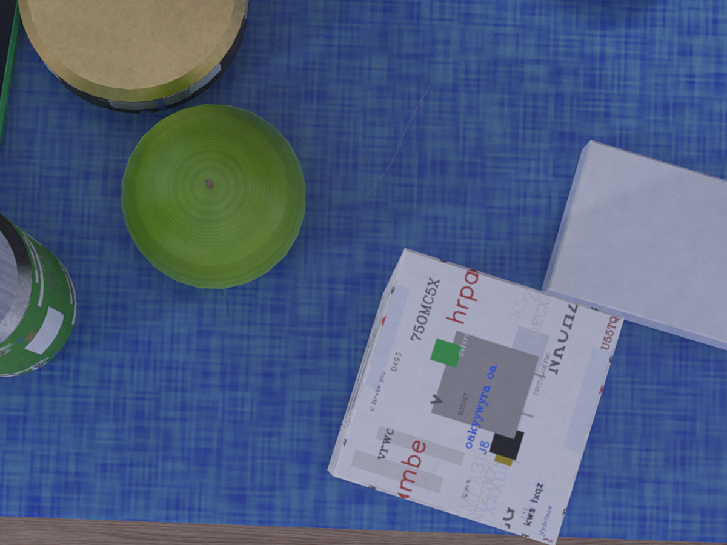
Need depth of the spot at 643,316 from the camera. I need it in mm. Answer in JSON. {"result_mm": 764}
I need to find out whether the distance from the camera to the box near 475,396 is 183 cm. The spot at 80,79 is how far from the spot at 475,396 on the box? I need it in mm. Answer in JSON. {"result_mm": 233}
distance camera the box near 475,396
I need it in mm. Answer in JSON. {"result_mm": 603}
